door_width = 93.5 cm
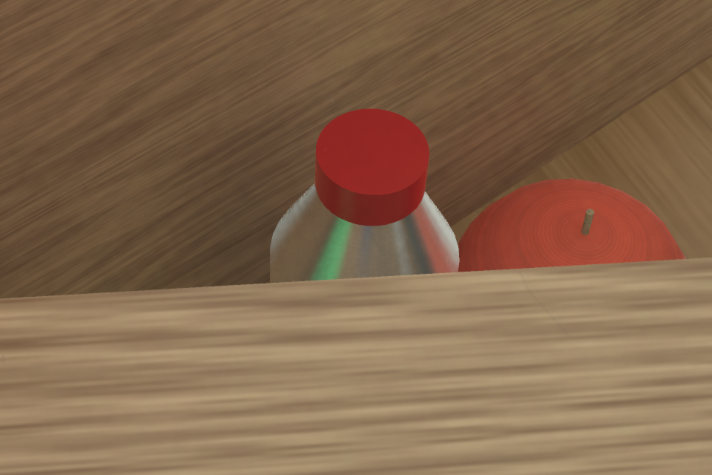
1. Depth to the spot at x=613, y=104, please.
about 60.8 cm
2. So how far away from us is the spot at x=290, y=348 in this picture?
about 22.1 cm
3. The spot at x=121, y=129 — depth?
about 40.9 cm
